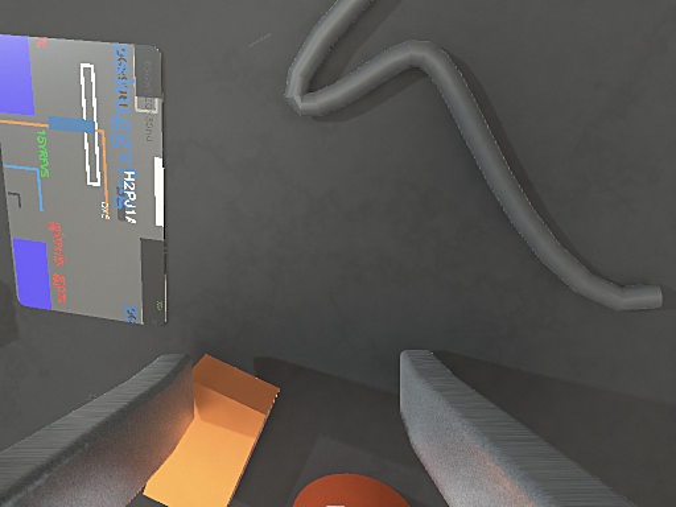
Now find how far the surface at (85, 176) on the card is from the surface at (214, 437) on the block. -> ~9cm
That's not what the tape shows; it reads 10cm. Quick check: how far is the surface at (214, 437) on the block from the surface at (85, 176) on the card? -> 10cm
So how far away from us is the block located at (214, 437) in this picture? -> ~18cm
